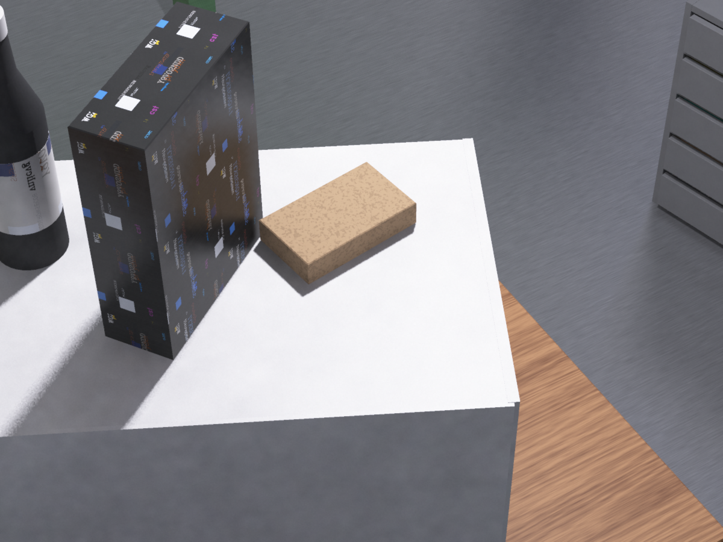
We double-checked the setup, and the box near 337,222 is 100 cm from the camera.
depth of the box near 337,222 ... 100 cm
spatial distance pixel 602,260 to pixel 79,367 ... 136.8 cm
